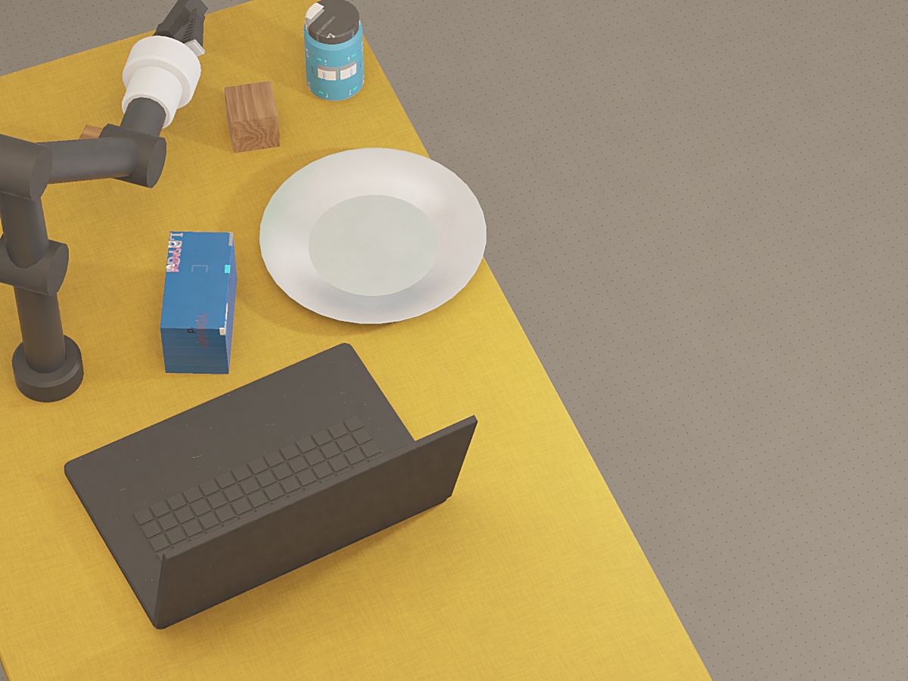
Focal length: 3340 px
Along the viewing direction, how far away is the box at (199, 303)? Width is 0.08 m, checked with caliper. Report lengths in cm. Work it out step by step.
Physical size ≈ 8.0 cm (as stated)
Opposite edges: (163, 299), (234, 305)
Size in the image = √((234 - 163)² + (305 - 299)²) = 71 px
Distance = focal length · physical size / size in the image = 3340 · 8.0 / 71 = 376.3 cm
